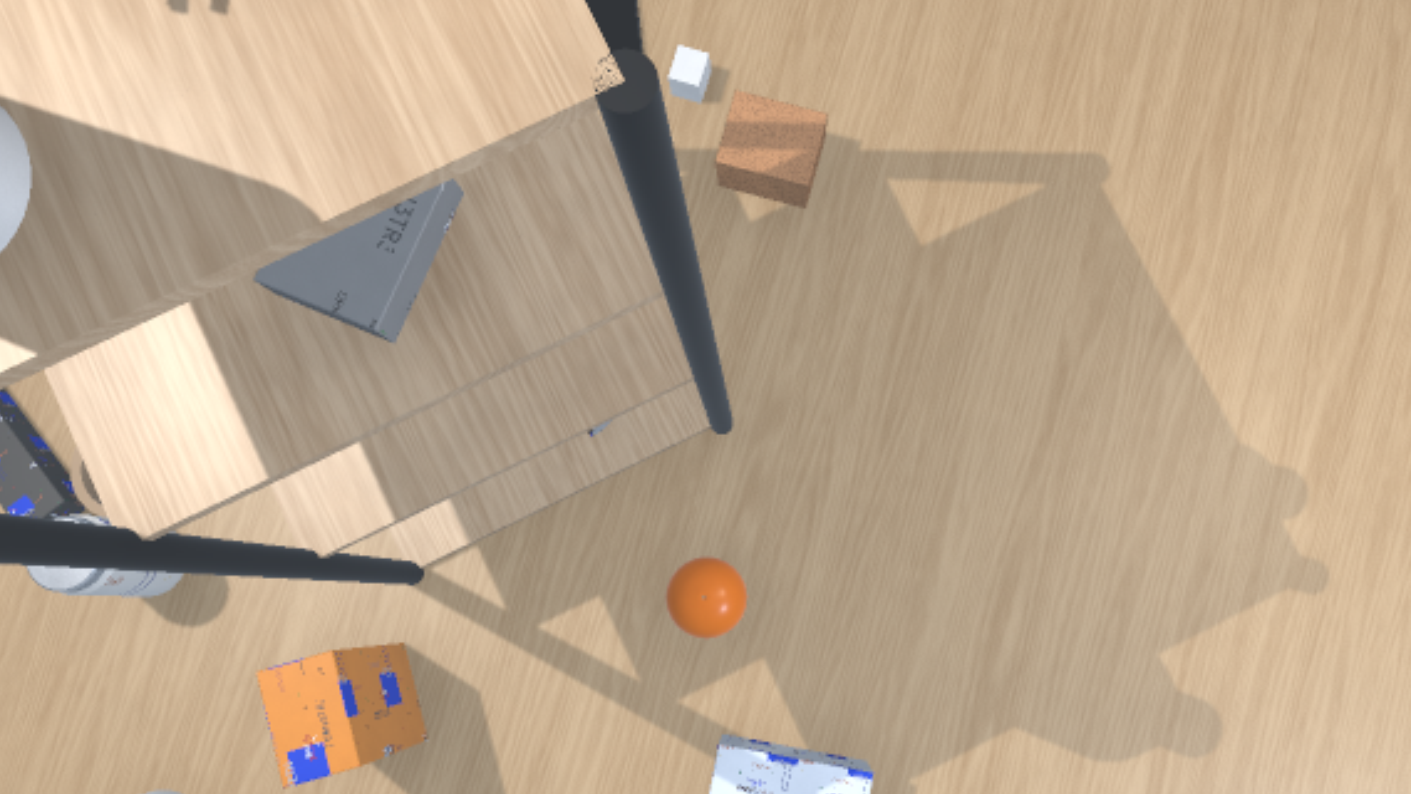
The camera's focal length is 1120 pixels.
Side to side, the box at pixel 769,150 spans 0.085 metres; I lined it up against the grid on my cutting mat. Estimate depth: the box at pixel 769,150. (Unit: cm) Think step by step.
Physical size = 8.5 cm (from the question)
Endpoints: (722, 136), (818, 161)
Size in the image = √((818 − 722)² + (161 − 136)²) = 99 px
Distance from the camera = focal length × physical size ÷ size in the image = 1120 × 8.5 ÷ 99 = 96.2 cm
